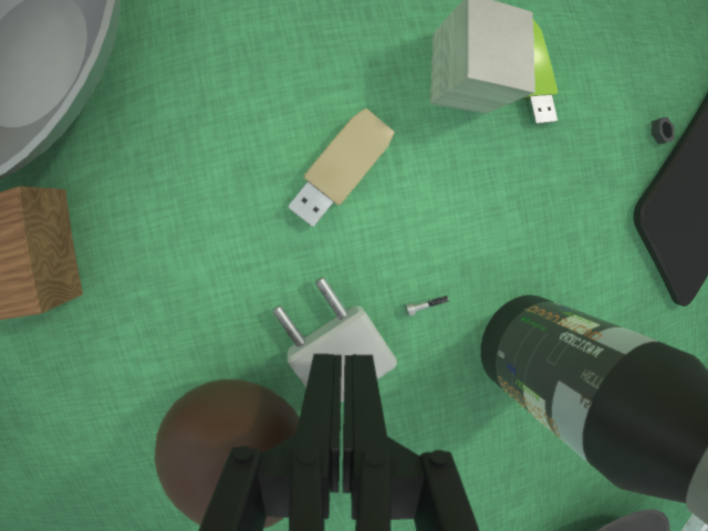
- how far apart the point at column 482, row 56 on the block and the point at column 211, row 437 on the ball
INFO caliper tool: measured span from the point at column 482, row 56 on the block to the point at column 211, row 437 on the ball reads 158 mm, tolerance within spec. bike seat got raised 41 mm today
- 158 mm
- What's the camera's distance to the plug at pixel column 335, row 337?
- approximately 164 mm
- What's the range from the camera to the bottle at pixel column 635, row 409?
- approximately 95 mm
